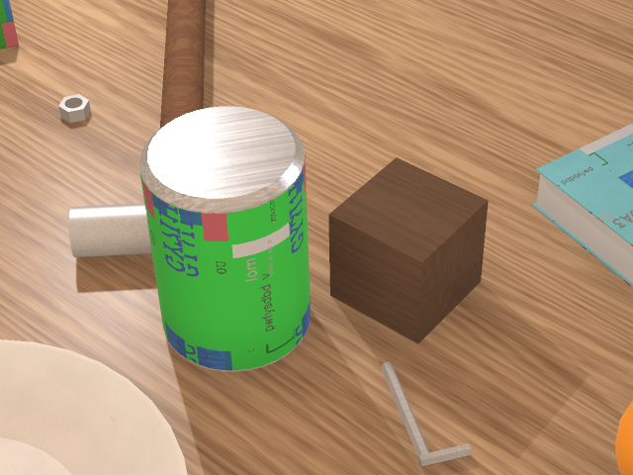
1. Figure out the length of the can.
Approx. 126 mm.
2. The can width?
Approx. 72 mm.
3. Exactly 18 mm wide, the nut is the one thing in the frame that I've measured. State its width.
18 mm.
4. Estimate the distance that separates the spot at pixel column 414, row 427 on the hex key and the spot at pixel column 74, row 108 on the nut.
Approx. 306 mm.
